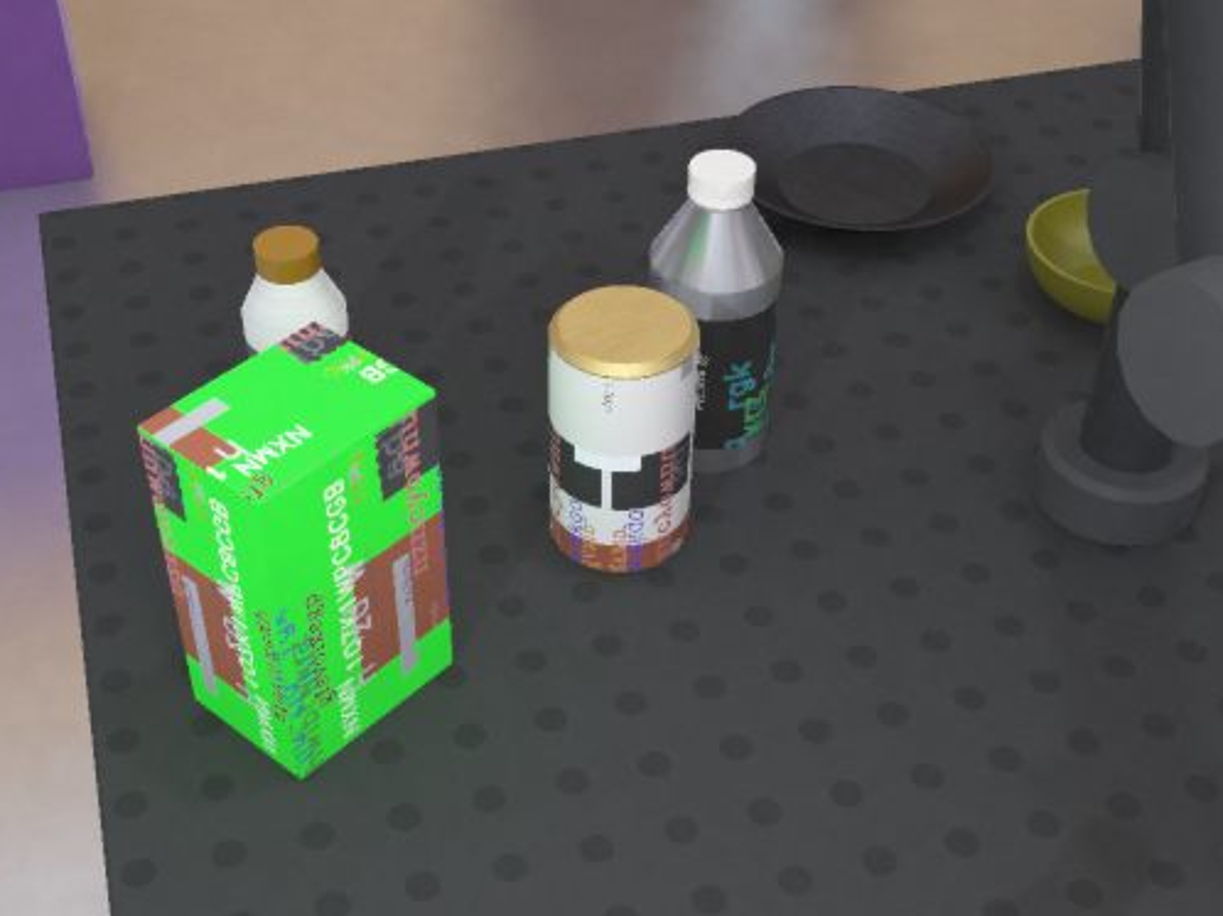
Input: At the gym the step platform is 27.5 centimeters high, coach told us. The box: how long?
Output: 17 centimeters
